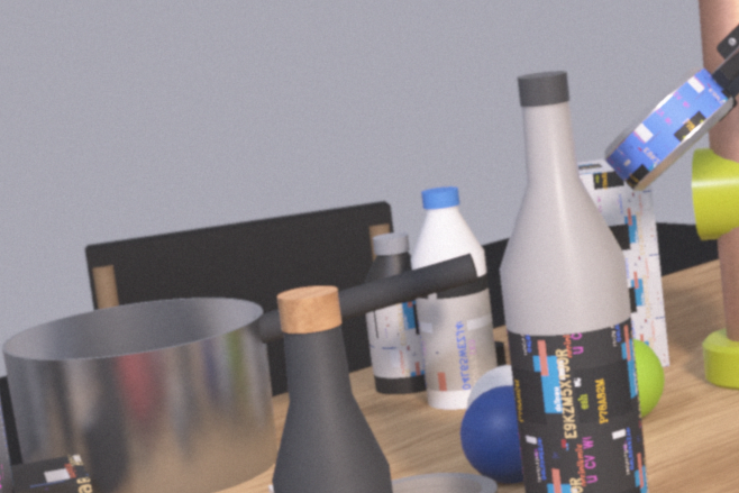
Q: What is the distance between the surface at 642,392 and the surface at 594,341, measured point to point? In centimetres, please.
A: approximately 33.9 centimeters
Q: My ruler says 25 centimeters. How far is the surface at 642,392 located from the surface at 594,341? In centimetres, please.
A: 25 centimeters
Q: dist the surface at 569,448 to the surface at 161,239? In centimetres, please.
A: approximately 122.5 centimeters
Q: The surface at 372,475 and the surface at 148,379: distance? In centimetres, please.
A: approximately 37.9 centimeters
